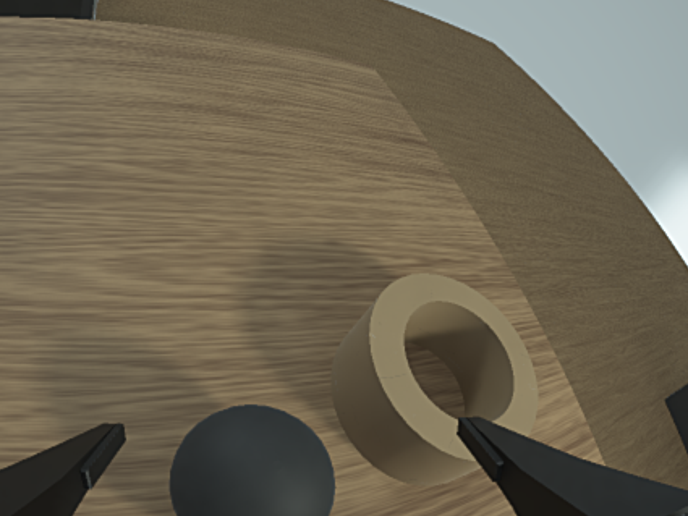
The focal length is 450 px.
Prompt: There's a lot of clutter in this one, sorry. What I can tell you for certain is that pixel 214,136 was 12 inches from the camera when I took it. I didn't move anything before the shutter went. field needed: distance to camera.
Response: 12 inches

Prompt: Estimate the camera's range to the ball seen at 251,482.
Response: 4.6 inches

